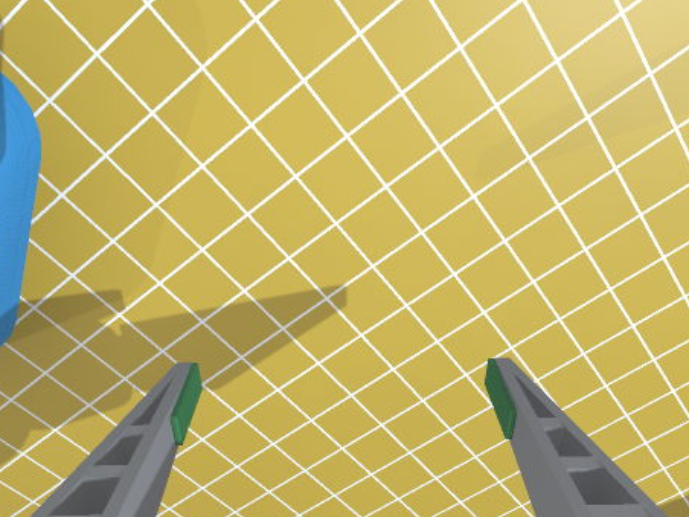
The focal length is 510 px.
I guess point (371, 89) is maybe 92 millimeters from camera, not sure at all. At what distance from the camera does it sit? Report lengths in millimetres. 152
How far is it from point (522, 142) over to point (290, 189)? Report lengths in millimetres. 76
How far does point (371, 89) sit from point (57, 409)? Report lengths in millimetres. 174
